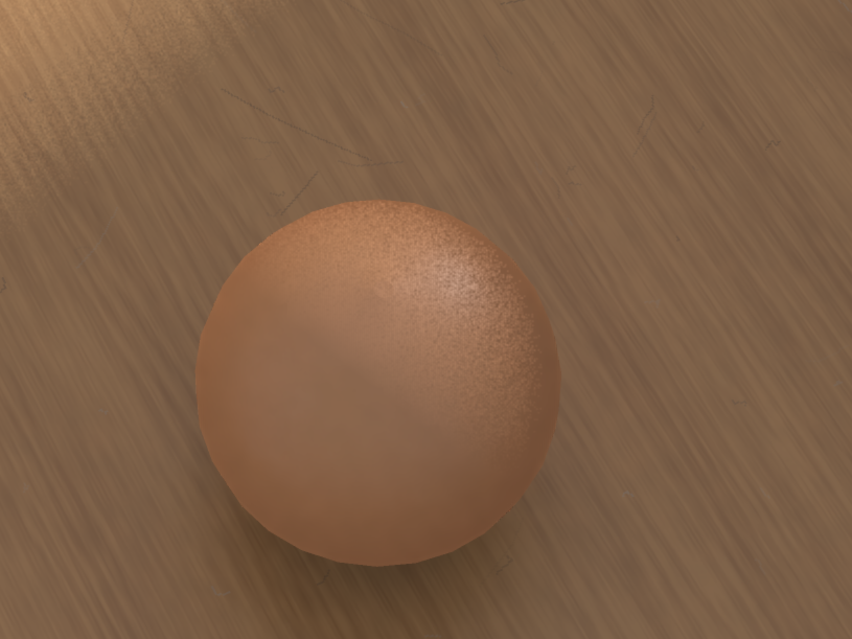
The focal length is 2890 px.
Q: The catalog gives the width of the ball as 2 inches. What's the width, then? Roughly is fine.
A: I'll go with the given 2 inches.
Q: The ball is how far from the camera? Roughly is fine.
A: The depth is 15 inches.
